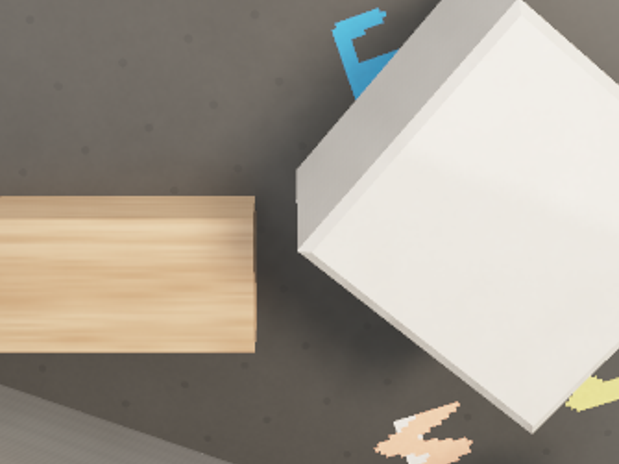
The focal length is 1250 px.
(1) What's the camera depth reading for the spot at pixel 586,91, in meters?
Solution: 0.126 m
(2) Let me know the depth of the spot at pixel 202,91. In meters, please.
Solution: 0.16 m
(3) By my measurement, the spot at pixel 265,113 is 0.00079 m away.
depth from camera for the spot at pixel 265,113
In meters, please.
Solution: About 0.161 m, going by the photo. Is 0.00079 m a typo?
